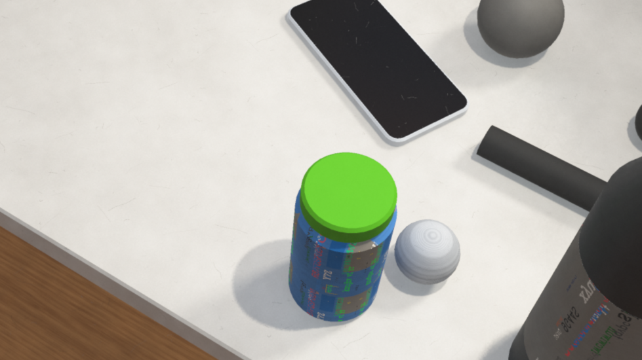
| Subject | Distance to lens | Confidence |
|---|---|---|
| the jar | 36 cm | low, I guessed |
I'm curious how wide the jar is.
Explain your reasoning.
Distance from the camera ≈ 53.3 cm
Opposite edges: (293, 225), (388, 248)
Size in the image = √((388 - 293)² + (248 - 225)²) = 98 px
Focal length ≈ 920 px
Real size = distance from the camera × size in the image / focal length = 53.3 × 98 / 920 = 5.7 cm
